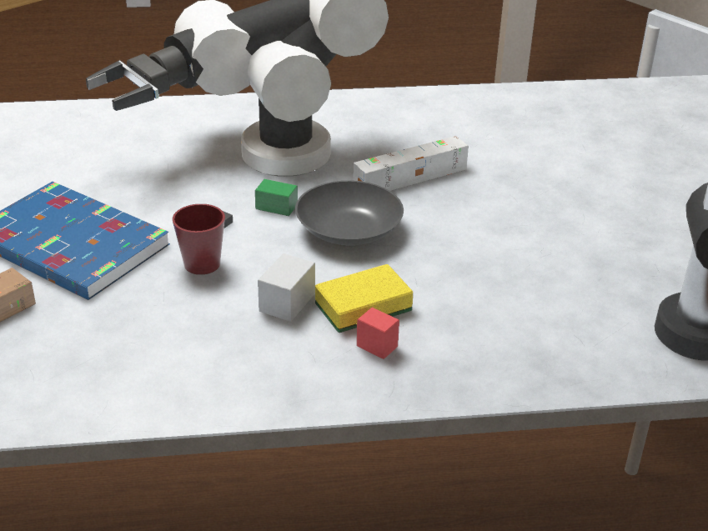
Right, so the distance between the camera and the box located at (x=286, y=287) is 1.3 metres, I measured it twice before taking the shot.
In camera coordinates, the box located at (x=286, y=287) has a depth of 1.3 metres.
